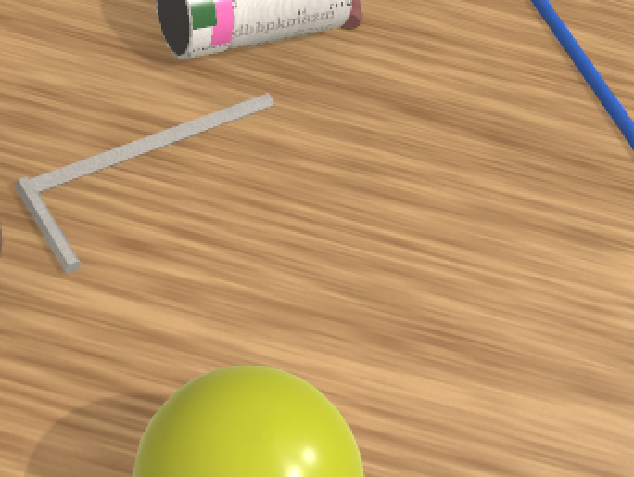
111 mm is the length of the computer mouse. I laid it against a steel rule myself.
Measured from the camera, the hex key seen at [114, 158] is 206 mm away.
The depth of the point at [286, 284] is 200 mm.
